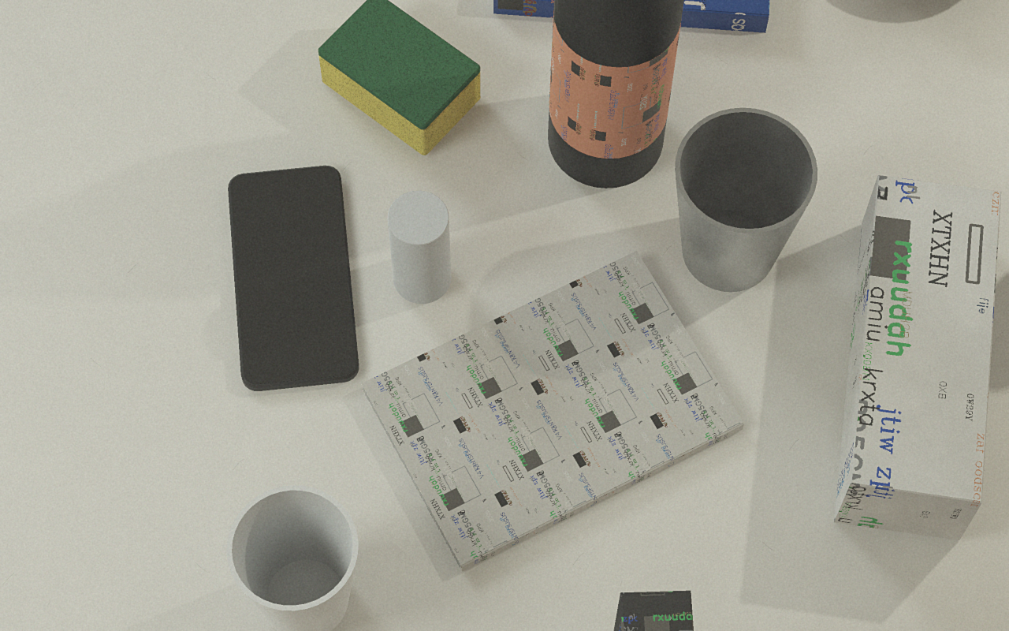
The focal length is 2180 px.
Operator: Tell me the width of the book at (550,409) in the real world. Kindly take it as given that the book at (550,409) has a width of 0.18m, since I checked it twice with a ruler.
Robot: 0.18m
